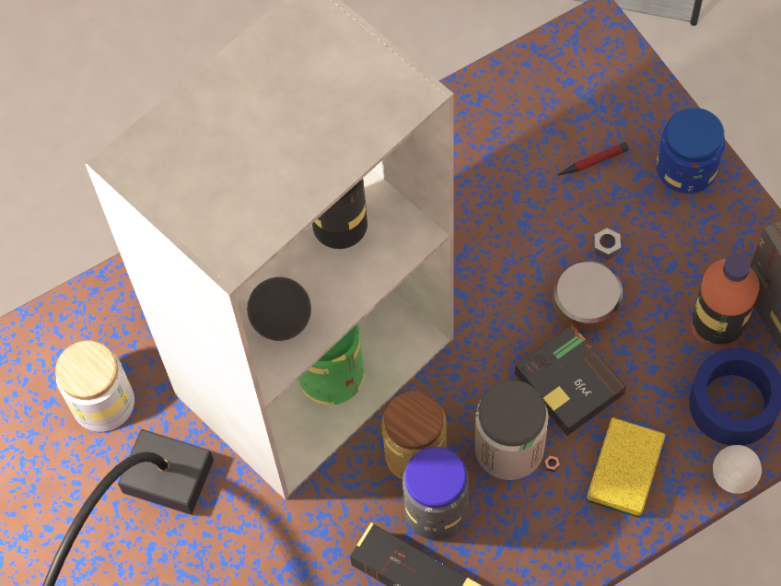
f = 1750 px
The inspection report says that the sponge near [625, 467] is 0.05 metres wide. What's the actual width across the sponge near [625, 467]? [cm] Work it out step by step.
Real size ≈ 5.0 cm (from the question)
So the width is 5.0 cm.
